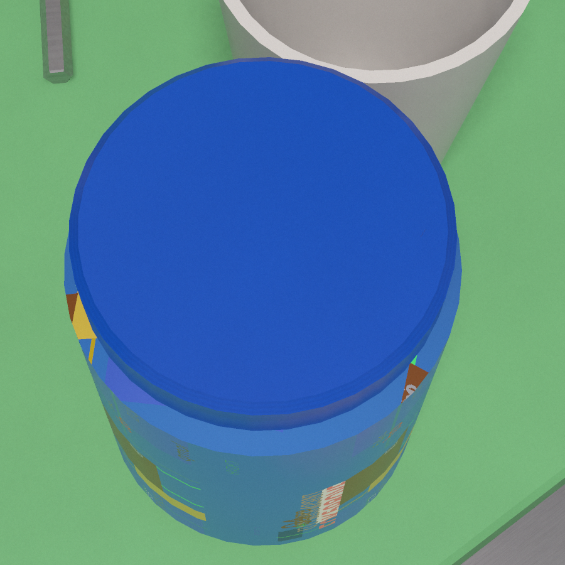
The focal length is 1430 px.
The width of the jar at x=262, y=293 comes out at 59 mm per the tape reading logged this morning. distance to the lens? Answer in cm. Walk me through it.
True size ≈ 5.9 cm (as stated)
Edges: (88, 365), (456, 227)
Apparent size = √((456 − 88)² + (365 − 227)²) = 393 px
Depth = focal length × true size ÷ apparent size = 1430 × 5.9 ÷ 393 = 21.5 cm
